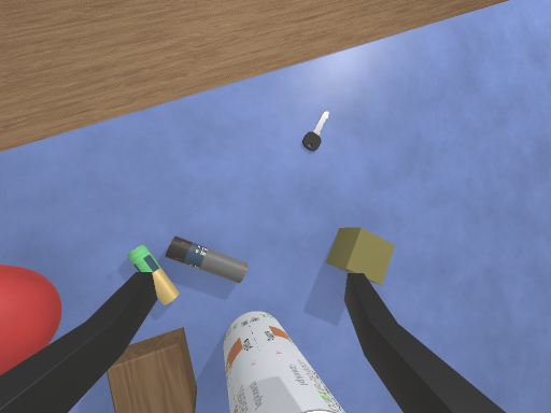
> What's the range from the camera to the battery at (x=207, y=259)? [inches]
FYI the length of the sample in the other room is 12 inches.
Maybe 7.8 inches.
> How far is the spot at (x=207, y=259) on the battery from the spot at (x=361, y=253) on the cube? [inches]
Close to 5.1 inches.
